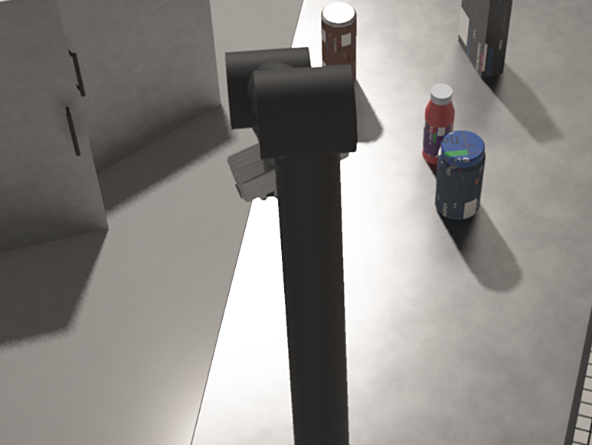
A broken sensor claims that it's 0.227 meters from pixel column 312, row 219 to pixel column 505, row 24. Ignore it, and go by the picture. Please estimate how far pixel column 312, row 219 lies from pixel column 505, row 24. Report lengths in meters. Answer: 0.885
